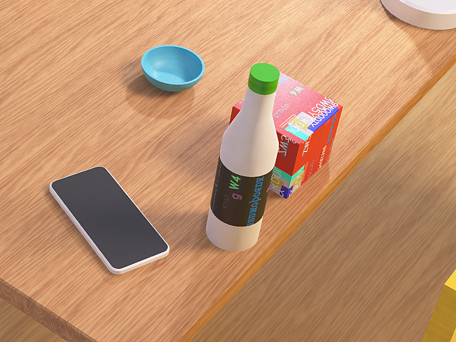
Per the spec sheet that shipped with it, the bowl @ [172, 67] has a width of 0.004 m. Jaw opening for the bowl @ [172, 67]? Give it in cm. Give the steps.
0.004 m can't be right, so I'll go by the picture.
Depth ≈ 150.6 cm
Edge pixels: (142, 68), (204, 68)
Apparent size = 204 − 142 = 62 px
Focal length ≈ 1190 px
Real size = depth × apparent size ÷ focal length = 150.6 × 62 ÷ 1190 = 7.8 cm
